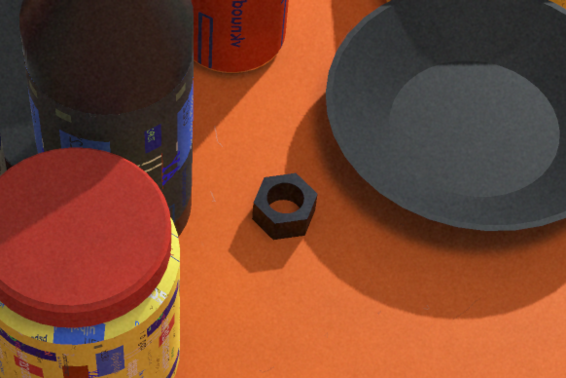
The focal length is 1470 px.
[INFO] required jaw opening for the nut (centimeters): 3
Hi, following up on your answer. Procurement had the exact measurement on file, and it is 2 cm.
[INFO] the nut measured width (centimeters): 2
